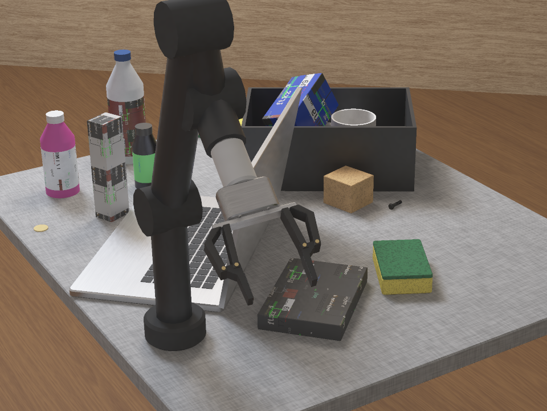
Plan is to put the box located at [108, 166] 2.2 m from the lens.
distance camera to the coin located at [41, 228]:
1.9 m
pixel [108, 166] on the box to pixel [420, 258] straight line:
0.5 m
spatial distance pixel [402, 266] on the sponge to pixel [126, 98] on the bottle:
0.7 m
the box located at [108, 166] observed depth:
1.9 m
